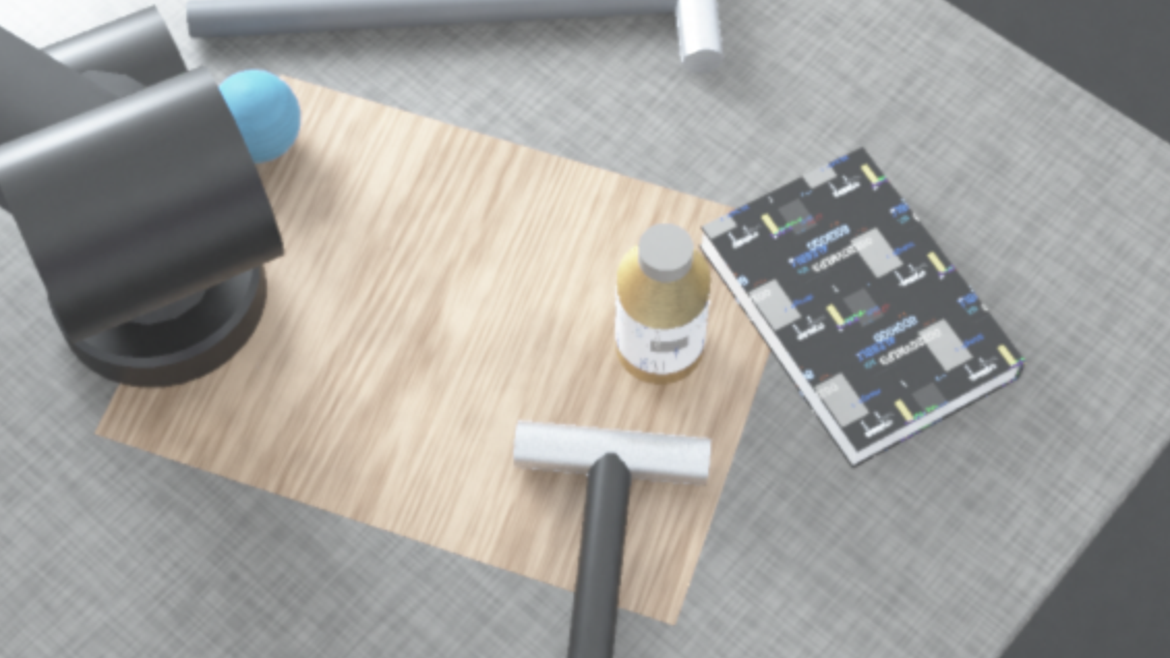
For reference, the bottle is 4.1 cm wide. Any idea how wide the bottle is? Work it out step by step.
True span = 4.1 cm (as stated)
There's nothing to calculate: the width is 4.1 cm.
